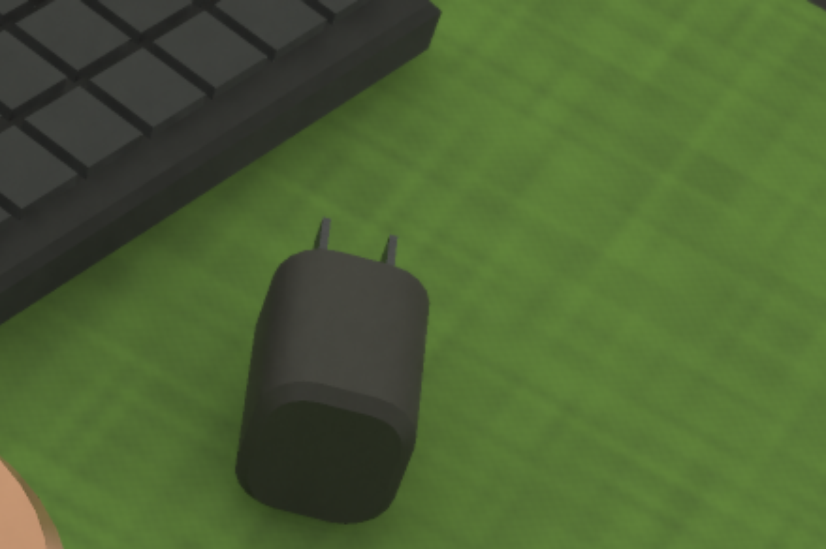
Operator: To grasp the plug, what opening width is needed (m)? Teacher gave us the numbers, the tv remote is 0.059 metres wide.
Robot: 0.032
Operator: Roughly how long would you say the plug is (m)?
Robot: 0.047
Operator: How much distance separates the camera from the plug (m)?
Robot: 0.77
